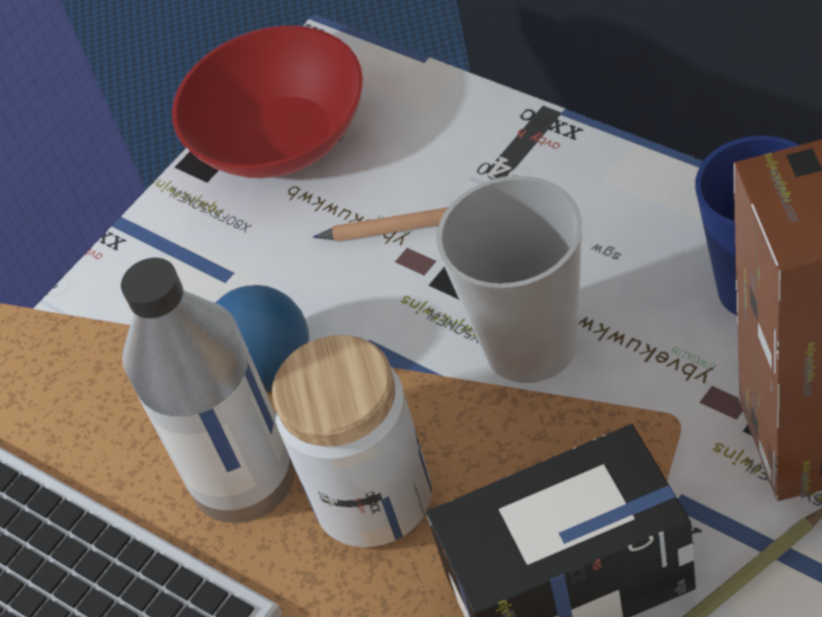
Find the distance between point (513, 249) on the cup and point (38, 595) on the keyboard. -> 34.6cm
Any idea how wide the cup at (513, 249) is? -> 7.3cm
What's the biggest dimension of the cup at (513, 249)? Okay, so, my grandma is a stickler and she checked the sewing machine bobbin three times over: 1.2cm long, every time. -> 12.2cm
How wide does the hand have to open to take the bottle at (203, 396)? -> 6.3cm
